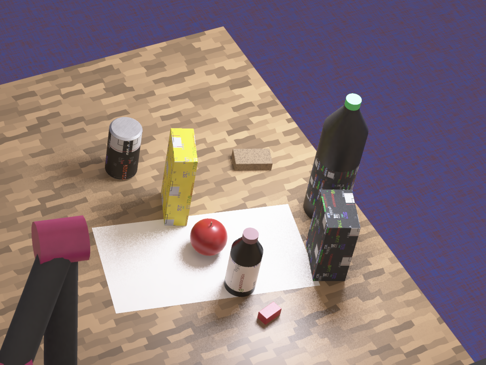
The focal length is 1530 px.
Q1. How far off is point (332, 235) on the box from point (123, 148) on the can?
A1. Estimated: 1.5 feet.

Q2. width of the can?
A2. Probably around 0.2 feet.

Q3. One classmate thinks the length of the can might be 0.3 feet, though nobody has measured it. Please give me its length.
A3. My estimate is 0.4 feet.

